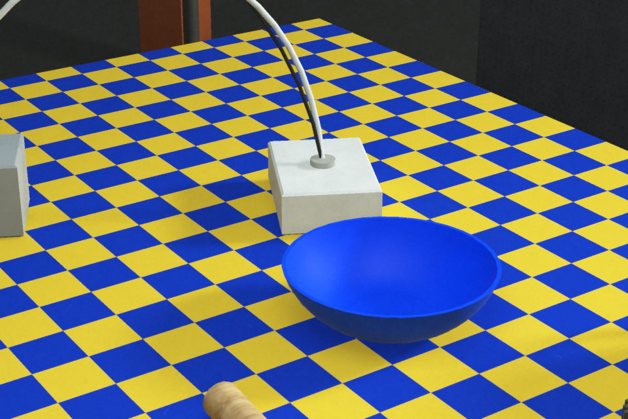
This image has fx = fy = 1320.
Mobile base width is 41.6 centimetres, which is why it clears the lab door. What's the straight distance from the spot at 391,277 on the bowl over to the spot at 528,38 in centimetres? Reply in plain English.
My estimate is 200.2 centimetres.
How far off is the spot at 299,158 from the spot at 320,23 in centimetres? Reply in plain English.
Just about 51.9 centimetres.
